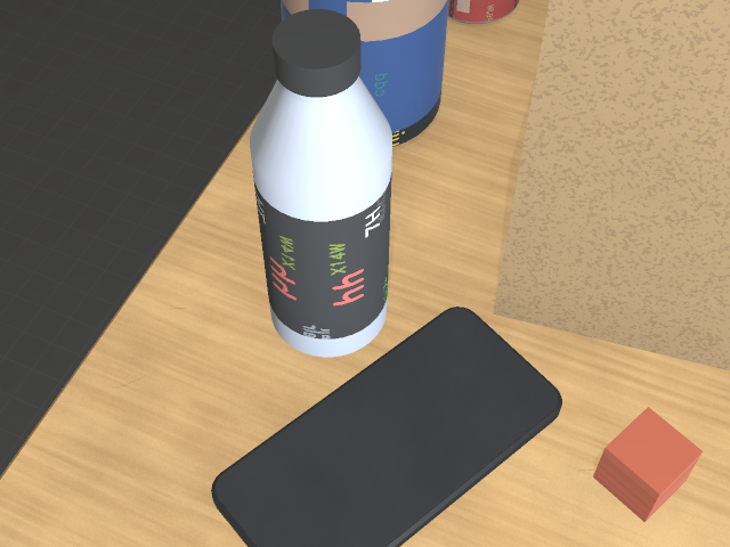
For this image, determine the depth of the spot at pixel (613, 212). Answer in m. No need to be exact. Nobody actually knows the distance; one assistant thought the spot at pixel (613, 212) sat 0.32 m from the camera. 0.41 m
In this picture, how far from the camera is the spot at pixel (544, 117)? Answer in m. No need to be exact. 0.38 m
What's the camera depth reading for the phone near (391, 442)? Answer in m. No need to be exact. 0.44 m
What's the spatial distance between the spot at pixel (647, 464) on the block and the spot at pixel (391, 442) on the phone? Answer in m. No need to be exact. 0.1 m
